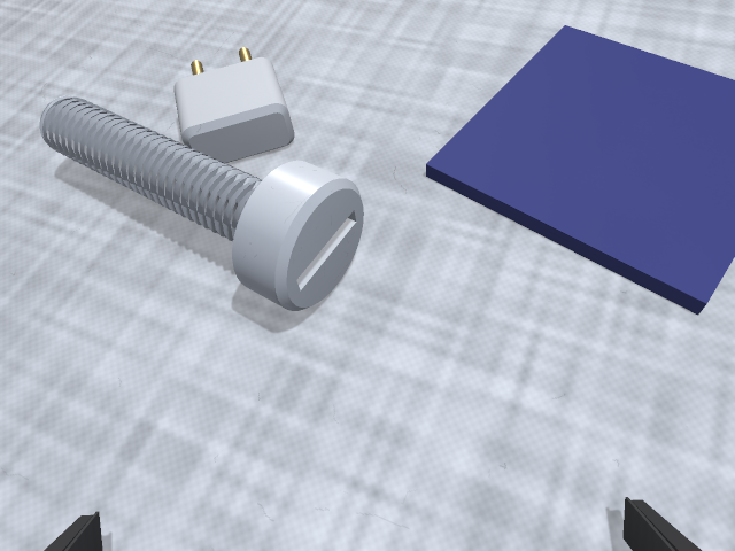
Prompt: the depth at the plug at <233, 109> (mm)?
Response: 184 millimeters.

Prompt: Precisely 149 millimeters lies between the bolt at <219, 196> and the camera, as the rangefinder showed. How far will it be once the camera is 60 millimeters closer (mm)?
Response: 89 millimeters.

